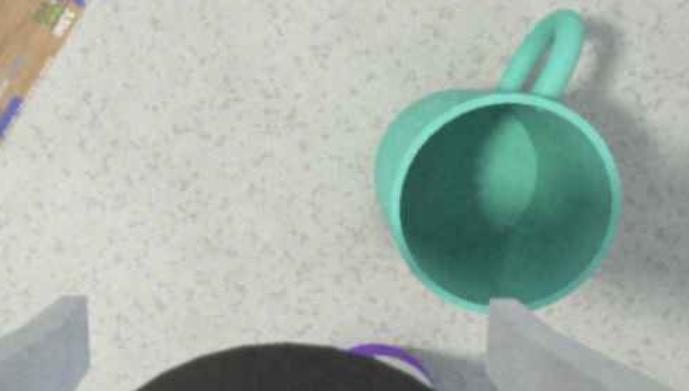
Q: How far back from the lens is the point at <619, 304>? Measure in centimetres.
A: About 34 centimetres.
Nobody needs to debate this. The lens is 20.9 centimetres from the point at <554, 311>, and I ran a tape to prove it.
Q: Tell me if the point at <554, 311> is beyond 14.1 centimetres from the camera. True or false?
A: True.
